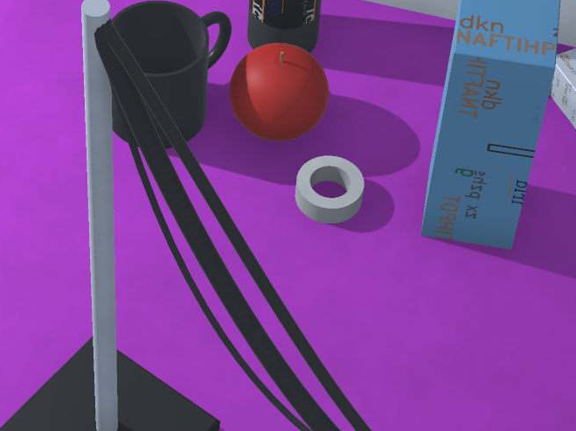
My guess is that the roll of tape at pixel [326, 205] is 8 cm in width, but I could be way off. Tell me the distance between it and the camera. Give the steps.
Real size ≈ 5.1 cm
Opposite edges: (296, 185), (362, 193)
Apparent size = √((362 - 296)² + (193 - 185)²) = 66 px
Focal length ≈ 1910 px
Depth = focal length × real size / apparent size = 1910 × 5.1 / 66 = 147.6 cm
